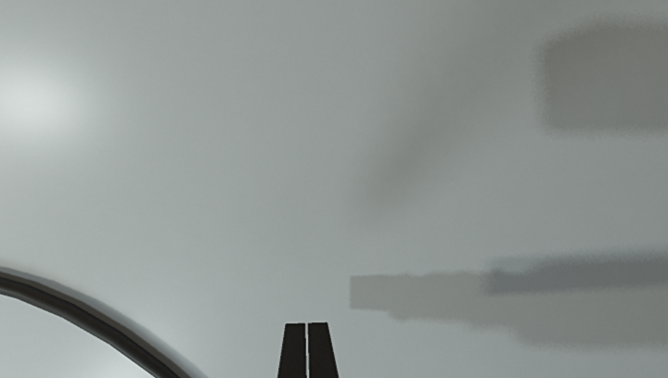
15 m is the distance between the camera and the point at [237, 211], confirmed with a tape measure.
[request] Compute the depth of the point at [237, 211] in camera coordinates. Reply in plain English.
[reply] Roughly 15 centimetres. The 15 m figure must have the wrong number or unit.
